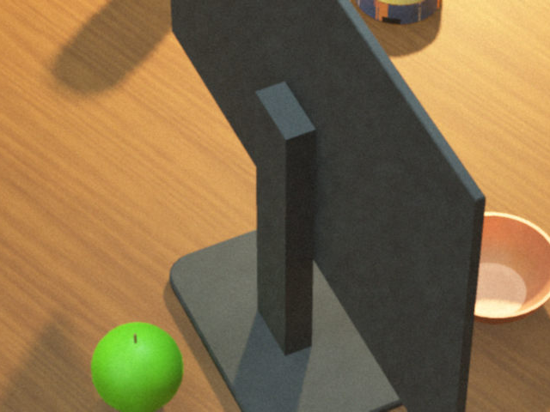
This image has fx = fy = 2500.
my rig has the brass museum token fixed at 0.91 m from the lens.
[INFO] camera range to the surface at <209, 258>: 2.16 m
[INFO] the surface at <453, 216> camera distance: 1.68 m
